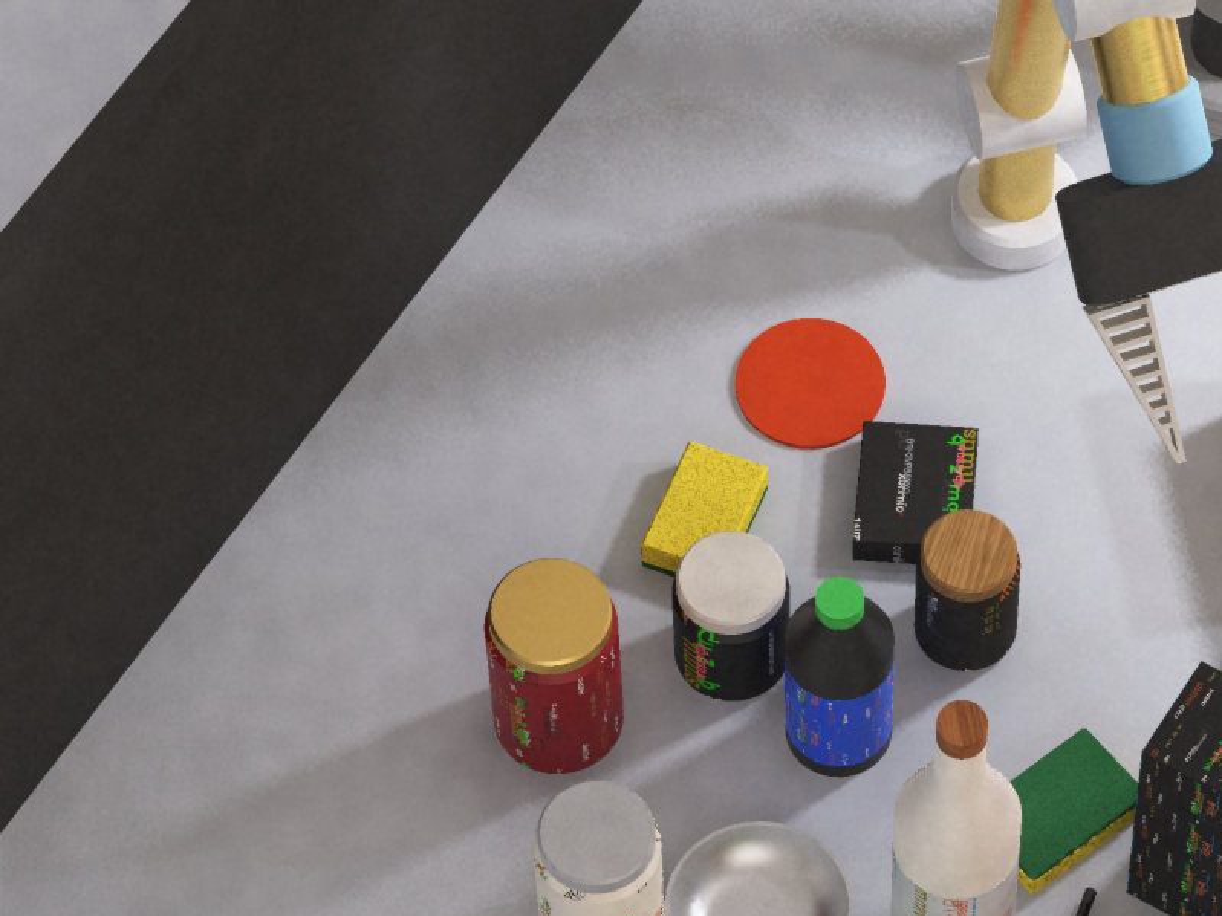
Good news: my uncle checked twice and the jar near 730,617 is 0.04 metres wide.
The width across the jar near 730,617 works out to 0.04 metres.
